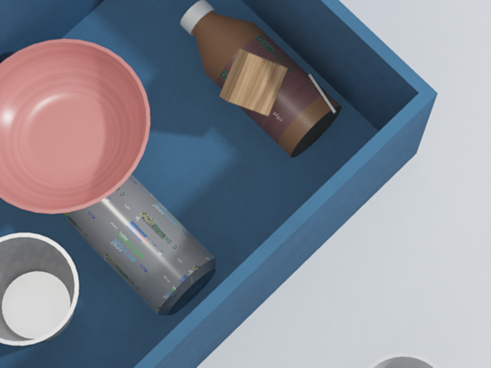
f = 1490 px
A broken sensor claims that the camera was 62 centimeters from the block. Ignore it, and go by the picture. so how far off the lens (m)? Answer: 1.21m.
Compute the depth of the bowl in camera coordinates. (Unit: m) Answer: 1.22m.
